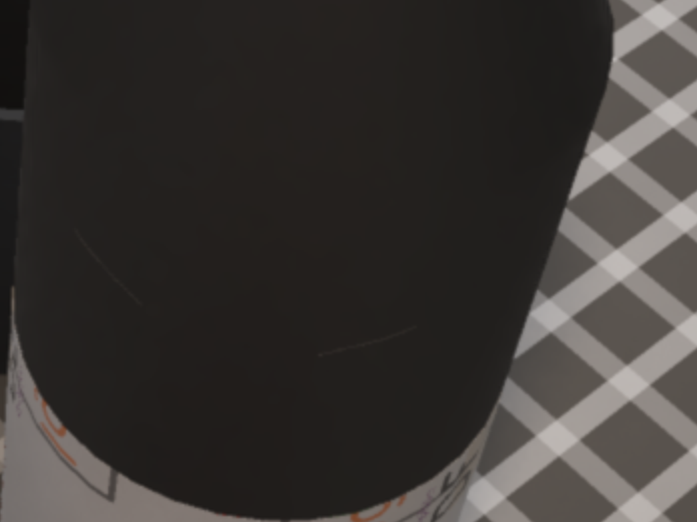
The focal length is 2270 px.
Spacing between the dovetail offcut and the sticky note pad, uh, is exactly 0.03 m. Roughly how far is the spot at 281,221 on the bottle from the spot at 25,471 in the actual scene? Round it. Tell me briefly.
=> ~0.11 m
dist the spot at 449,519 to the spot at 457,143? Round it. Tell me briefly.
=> Straight line: 0.11 m.
